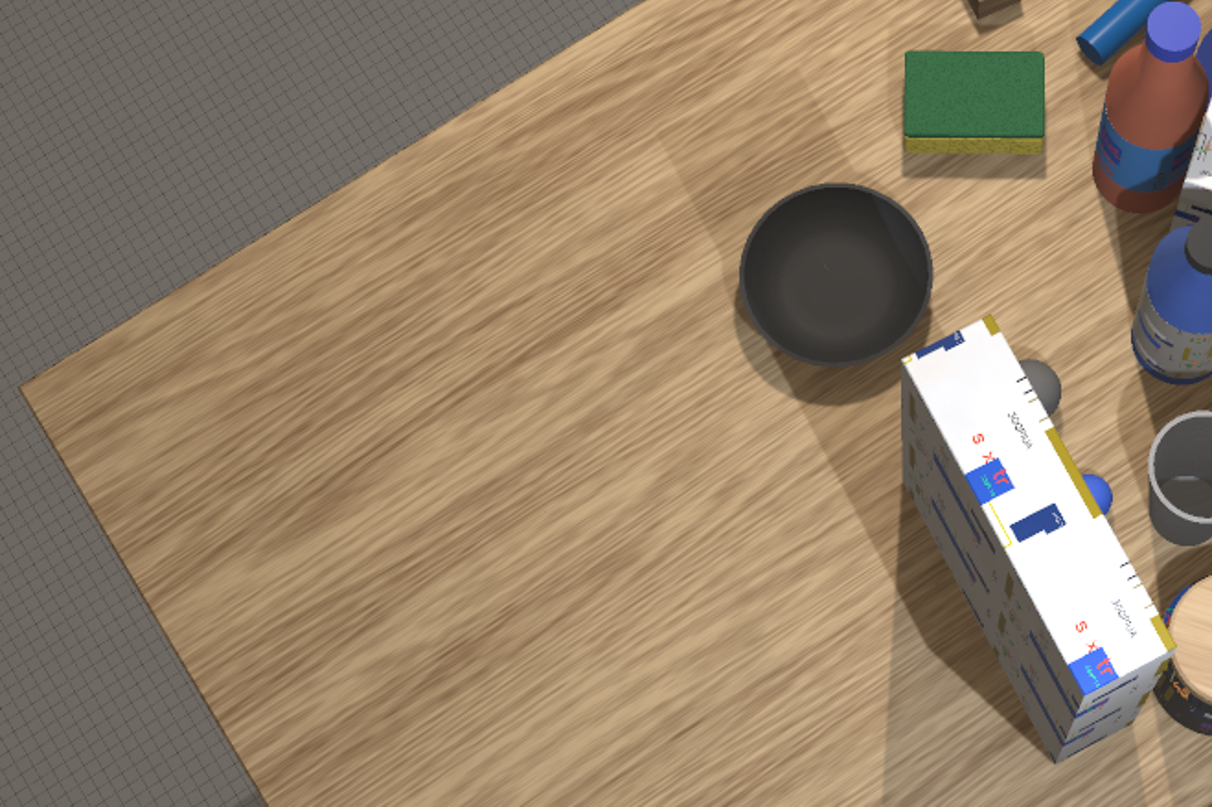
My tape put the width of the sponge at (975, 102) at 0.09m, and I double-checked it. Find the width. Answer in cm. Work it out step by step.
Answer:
Physical size ≈ 9.0 cm (your figure)
So the width is 9.0 cm.
